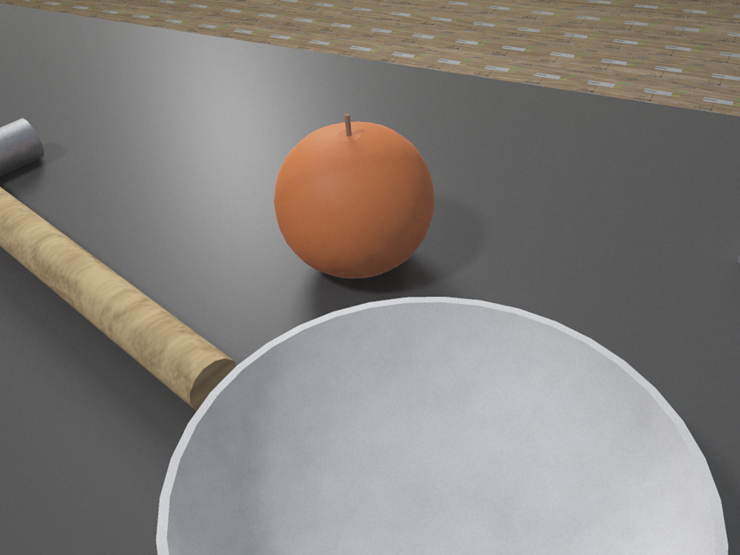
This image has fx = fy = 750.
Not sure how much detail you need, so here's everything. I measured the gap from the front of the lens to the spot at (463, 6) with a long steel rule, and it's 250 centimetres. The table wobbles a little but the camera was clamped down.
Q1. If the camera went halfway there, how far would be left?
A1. 125 centimetres.

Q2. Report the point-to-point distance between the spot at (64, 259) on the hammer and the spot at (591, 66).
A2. 203.5 centimetres.

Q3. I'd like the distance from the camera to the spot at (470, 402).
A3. 23.4 centimetres.

